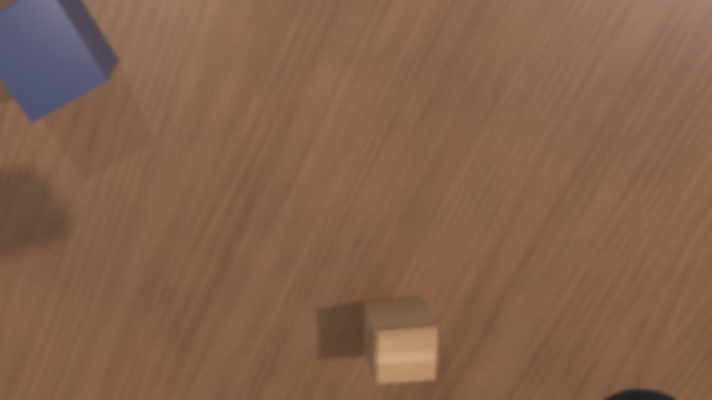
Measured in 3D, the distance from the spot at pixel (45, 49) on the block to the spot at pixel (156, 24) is 4 cm.
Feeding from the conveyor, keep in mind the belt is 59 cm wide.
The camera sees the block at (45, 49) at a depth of 19 cm.
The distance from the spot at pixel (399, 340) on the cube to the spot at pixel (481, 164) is 6 cm.
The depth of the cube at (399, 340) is 25 cm.
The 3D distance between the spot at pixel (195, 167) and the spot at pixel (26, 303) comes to 7 cm.
